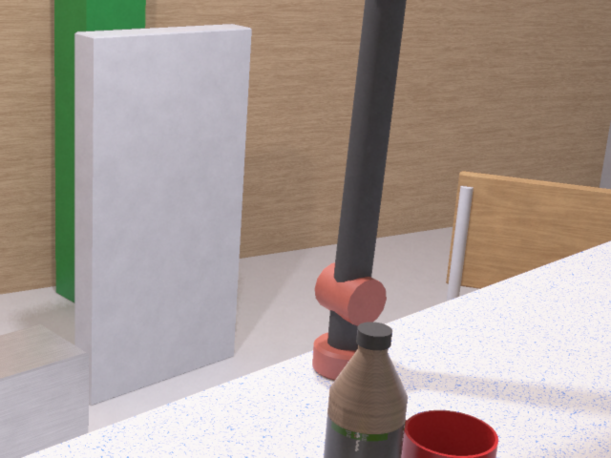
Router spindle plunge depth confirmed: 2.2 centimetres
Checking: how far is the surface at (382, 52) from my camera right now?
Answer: approximately 111.6 centimetres
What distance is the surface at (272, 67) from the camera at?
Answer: approximately 392 centimetres
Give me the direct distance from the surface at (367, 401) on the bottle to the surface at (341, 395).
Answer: approximately 2.4 centimetres
